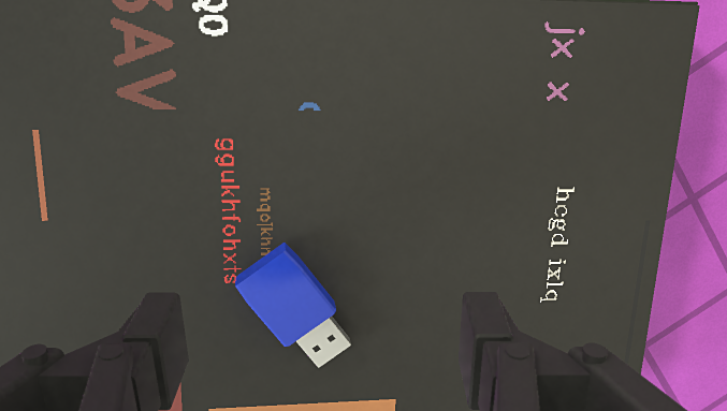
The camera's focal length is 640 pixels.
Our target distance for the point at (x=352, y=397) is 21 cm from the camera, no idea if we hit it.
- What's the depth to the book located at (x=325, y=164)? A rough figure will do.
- I'd say 18 cm.
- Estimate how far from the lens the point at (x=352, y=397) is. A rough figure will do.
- I'd estimate 20 cm.
